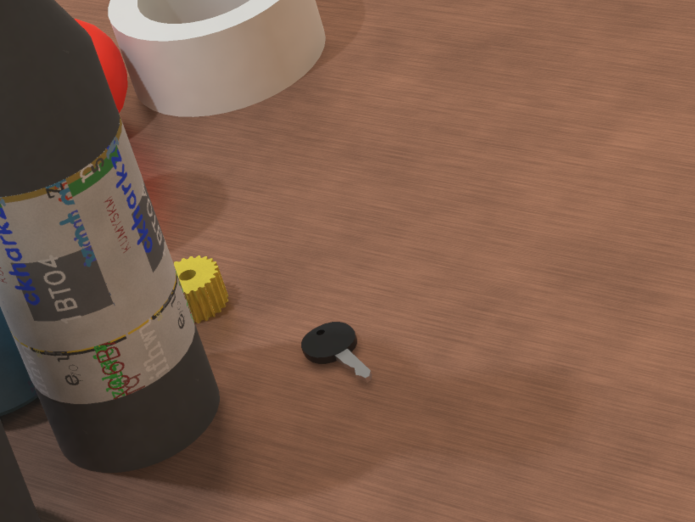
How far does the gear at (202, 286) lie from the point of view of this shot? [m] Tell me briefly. 1.12 meters, roughly.
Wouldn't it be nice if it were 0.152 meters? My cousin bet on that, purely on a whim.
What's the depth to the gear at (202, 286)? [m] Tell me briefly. Close to 1.12 meters.
